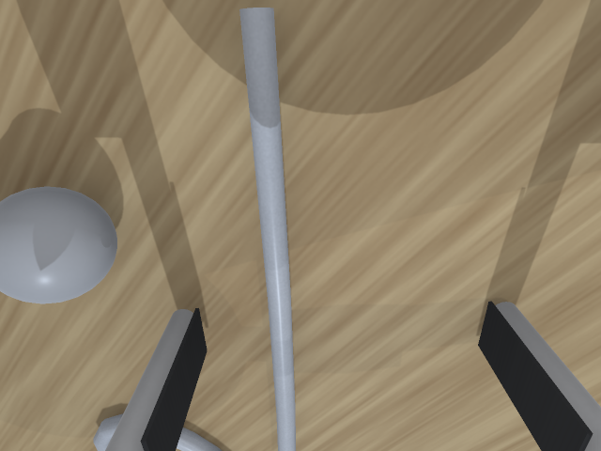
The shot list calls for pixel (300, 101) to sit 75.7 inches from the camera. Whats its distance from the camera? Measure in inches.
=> Close to 3.2 inches.
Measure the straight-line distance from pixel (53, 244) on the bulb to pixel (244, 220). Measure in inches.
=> Roughly 1.7 inches in a straight line.
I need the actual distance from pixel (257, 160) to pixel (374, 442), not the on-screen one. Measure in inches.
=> That's roughly 4.7 inches.
